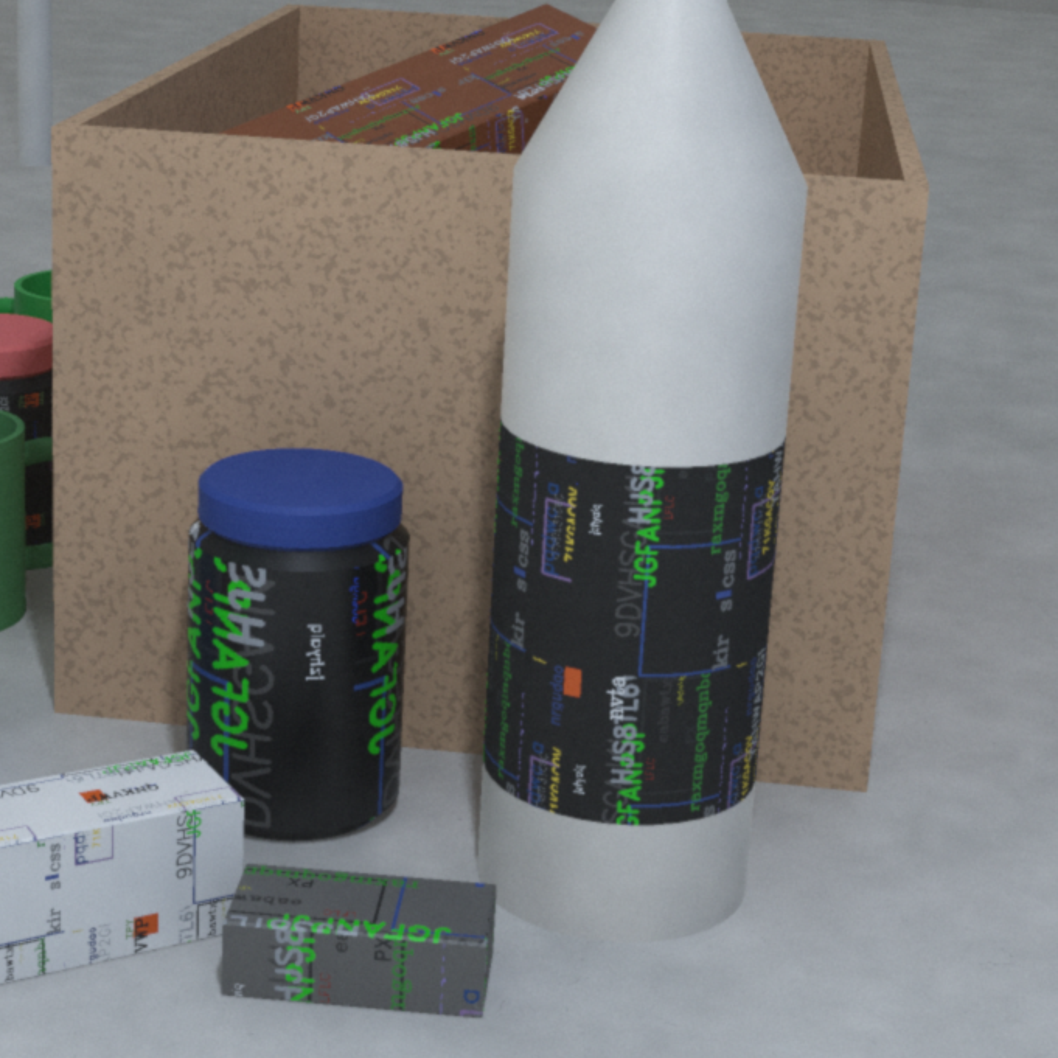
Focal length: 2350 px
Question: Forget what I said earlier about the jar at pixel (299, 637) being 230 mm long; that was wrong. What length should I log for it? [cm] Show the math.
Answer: Depth ≈ 78.9 cm
Opposite edges: (294, 840), (300, 448)
Size in pixels = √((300 - 294)² + (840 - 448)²) = 392 px
True size = depth · size in pixels / focal length = 78.9 · 392 / 2350 = 13.2 cm
